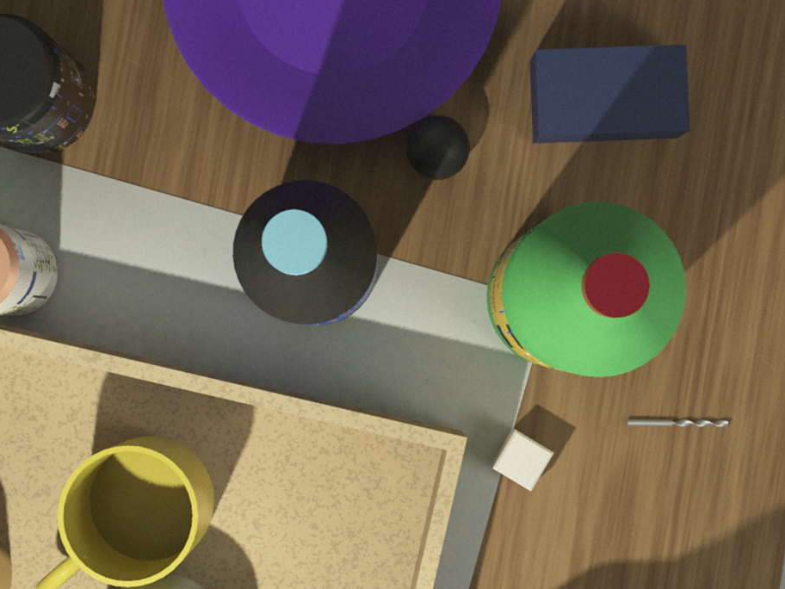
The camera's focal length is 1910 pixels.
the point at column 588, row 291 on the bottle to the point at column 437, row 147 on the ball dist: 0.294 meters.
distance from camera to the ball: 1.156 meters.
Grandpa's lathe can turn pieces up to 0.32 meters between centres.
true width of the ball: 0.039 meters.
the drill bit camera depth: 1.183 meters.
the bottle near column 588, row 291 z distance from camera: 0.88 meters.
